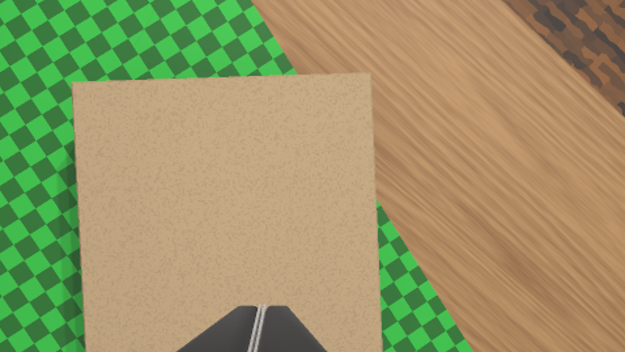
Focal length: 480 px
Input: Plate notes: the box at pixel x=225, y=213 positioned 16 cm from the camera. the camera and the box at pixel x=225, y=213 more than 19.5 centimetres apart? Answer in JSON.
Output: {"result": false}
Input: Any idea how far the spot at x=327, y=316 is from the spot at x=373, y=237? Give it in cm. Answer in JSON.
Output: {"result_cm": 3.1}
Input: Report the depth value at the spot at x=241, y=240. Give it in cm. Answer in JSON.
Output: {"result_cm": 16.1}
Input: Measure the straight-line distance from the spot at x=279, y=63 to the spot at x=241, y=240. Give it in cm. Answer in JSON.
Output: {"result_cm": 8.2}
